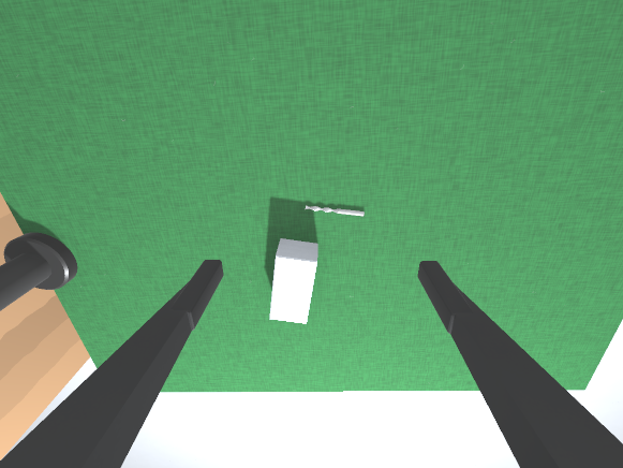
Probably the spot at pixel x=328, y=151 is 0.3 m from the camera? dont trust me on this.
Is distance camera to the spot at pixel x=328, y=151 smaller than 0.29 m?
no

